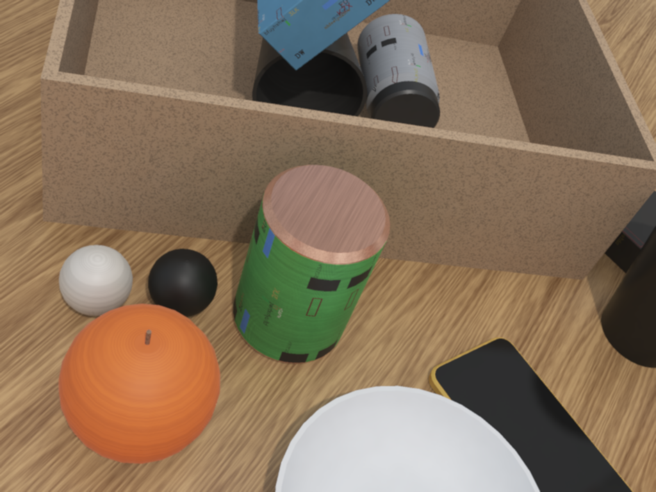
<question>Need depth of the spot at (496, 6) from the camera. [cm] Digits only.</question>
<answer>77</answer>
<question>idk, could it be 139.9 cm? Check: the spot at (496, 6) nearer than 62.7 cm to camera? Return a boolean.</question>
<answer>False</answer>
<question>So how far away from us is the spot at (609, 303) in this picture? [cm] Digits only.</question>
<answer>59.3</answer>
